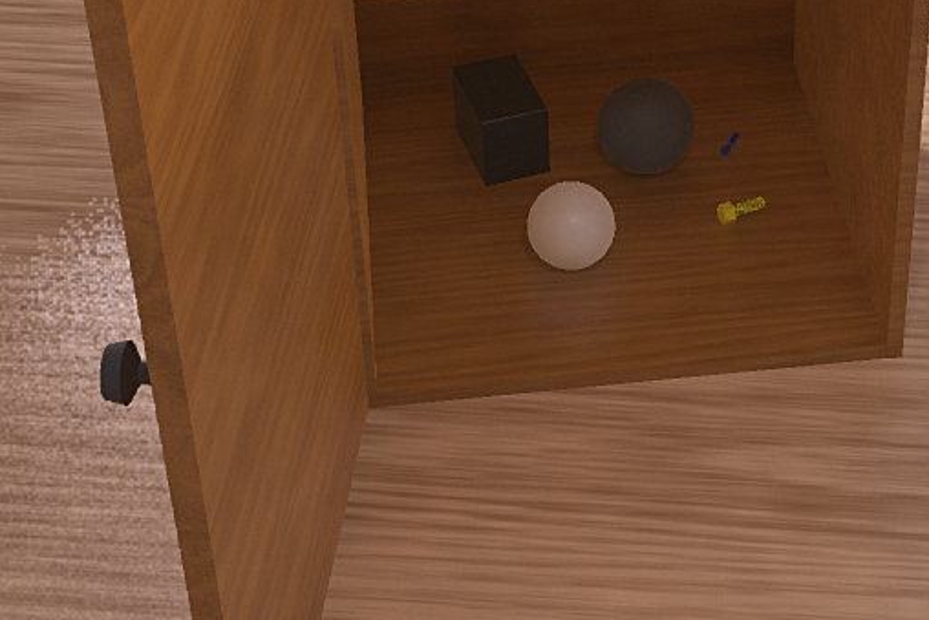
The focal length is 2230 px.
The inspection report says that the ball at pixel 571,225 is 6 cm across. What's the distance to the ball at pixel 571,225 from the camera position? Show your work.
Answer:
Actual size ≈ 6.0 cm (as stated)
Opposite edges: (527, 224), (613, 224)
Size in pixels = 613 - 527 = 86 px
Distance from the camera = focal length · actual size / size in pixels = 2230 · 6.0 / 86 = 155.6 cm
